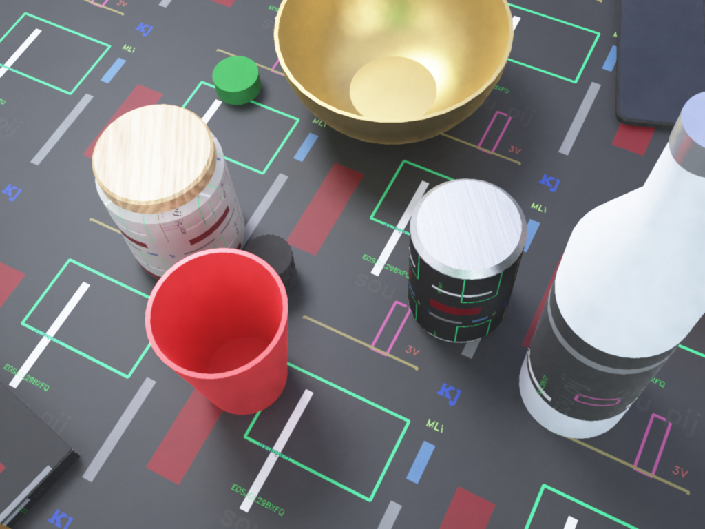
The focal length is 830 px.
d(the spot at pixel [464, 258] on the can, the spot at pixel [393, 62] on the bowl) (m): 0.277
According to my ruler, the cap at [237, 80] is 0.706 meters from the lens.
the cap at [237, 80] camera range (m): 0.706
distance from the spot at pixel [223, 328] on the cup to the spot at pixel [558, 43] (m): 0.391
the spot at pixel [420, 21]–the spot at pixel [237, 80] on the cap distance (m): 0.168
